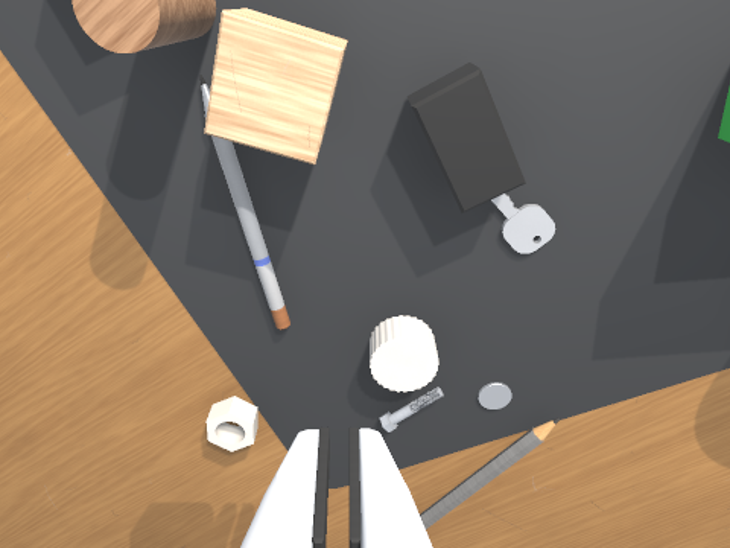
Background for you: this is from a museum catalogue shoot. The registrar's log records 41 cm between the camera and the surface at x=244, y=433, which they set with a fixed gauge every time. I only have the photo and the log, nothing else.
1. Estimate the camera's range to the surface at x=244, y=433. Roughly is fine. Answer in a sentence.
It's 41 cm, as stated.
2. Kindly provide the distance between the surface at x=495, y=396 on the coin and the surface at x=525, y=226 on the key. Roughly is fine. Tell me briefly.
Straight line: 14 cm.
